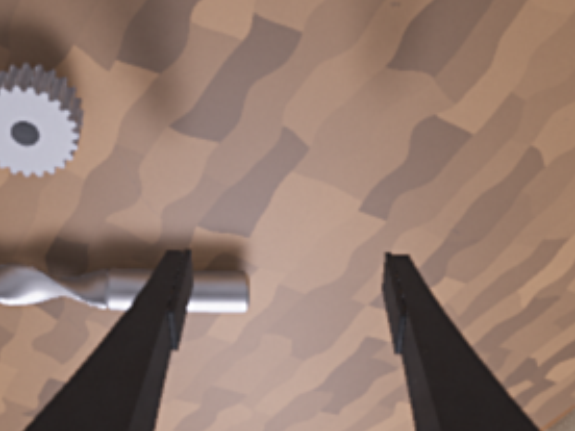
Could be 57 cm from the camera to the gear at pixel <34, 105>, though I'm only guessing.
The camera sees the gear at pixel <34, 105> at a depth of 13.1 cm.
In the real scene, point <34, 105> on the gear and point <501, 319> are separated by 17.3 cm, point to point.
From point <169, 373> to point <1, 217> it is 8.7 cm.
